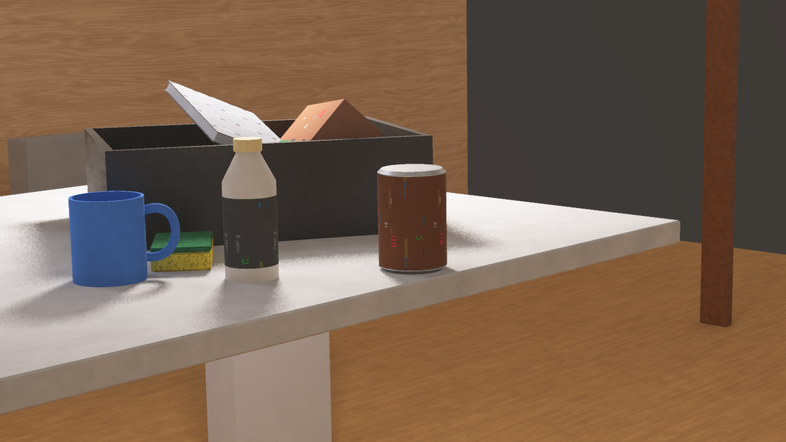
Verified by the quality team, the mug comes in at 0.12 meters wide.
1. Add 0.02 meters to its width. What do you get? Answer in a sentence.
That would be 0.14 meters.
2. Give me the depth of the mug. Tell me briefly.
Depth: 1.49 meters.
